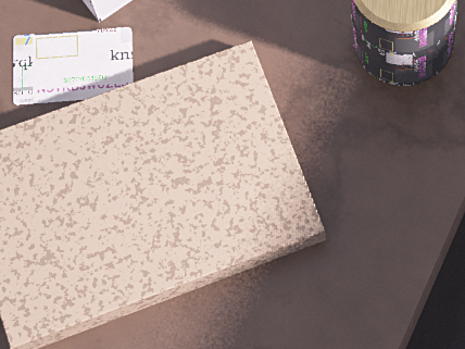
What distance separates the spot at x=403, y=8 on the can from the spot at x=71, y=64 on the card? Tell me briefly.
It comes to 0.26 m.
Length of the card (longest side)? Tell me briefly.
Around 0.09 m long.
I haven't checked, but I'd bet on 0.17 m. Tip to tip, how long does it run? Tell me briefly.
Roughly 0.09 m at its longest.
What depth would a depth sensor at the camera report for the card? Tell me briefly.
Somewhere near 1.38 m.
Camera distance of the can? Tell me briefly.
1.28 m.
